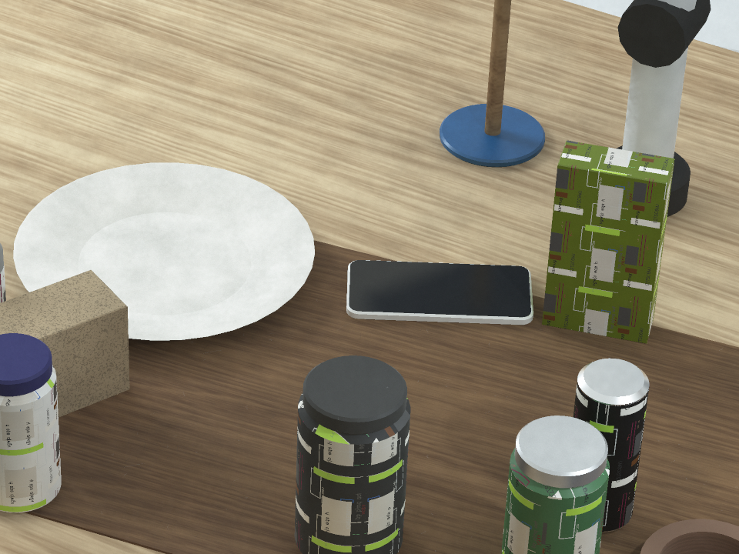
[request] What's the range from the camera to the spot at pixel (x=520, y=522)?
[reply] Roughly 6 feet.
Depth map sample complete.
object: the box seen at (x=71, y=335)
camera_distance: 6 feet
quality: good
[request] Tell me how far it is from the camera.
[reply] 6 feet.
